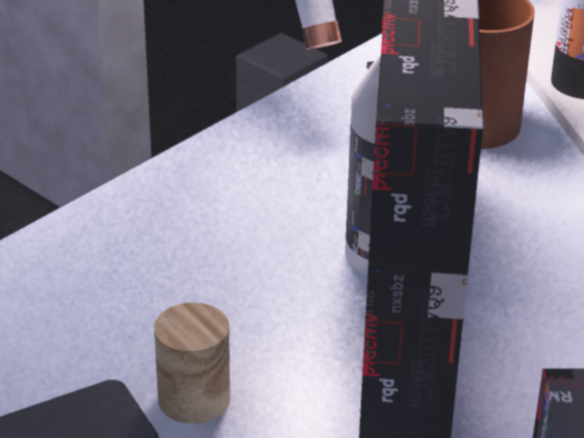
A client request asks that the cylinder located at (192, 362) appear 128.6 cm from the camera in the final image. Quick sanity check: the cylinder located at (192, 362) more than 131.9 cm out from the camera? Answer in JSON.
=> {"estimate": false}
